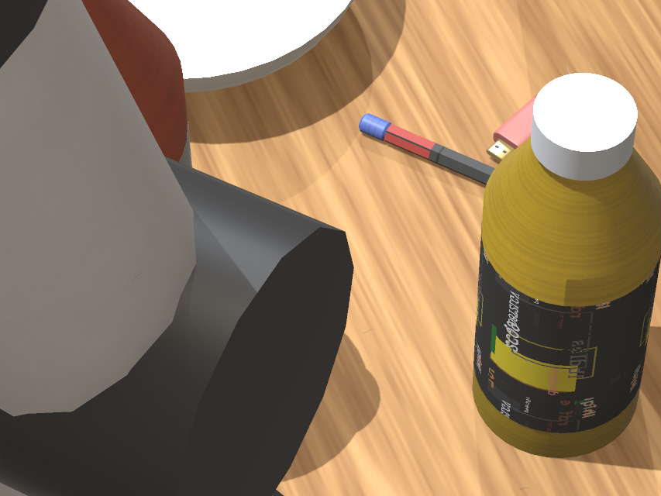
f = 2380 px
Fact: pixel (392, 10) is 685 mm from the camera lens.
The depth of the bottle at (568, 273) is 533 mm.
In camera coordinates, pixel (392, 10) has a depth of 685 mm.
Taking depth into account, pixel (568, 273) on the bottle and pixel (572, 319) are 17 mm apart.
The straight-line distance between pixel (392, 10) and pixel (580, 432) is 158 mm.
